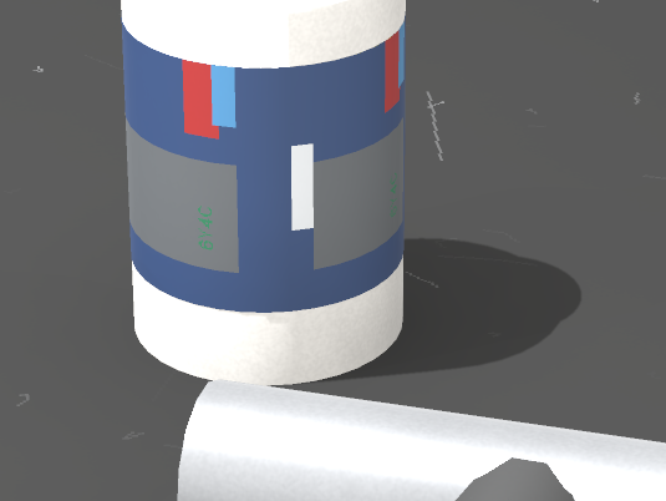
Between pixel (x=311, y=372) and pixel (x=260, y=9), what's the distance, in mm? 72mm
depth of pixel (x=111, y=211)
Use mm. 562mm
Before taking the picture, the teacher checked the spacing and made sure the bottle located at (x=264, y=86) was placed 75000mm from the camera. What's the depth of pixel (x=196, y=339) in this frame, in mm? 499mm
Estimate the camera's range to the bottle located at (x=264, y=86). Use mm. Roughly 472mm. The 75000mm figure must have the wrong number or unit.
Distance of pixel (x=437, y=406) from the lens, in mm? 492mm
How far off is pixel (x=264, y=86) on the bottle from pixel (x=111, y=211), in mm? 98mm
